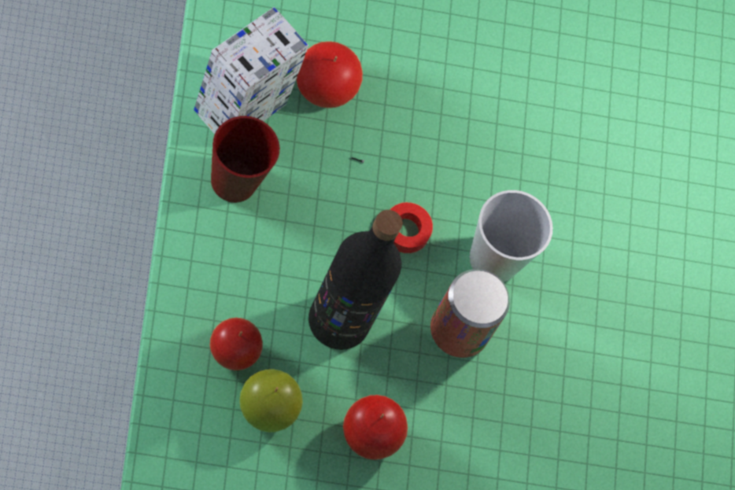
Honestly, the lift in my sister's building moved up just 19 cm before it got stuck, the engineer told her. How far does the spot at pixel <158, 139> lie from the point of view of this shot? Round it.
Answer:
Depth: 430 cm.
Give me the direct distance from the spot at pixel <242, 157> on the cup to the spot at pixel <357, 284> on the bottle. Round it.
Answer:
It's about 31 cm.
